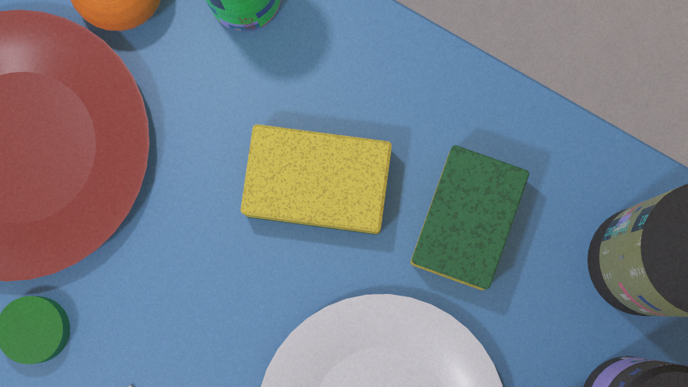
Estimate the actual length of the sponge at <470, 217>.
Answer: Approximately 8.7 centimeters
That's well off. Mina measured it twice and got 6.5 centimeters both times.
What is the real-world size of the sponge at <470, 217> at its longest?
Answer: 6.5 centimeters
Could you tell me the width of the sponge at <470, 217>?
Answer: Approximately 4.2 centimeters
